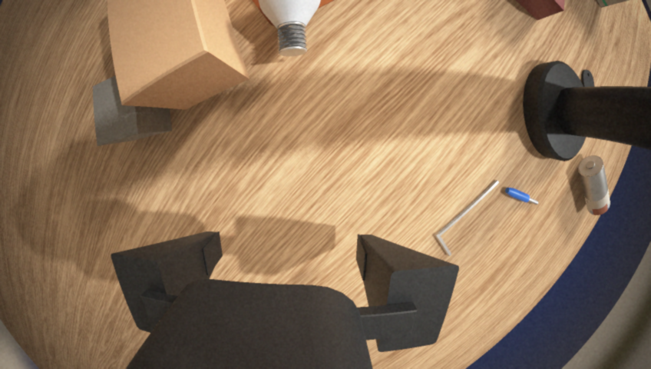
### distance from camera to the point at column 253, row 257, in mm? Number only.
181

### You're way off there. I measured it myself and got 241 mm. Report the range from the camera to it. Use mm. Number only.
241

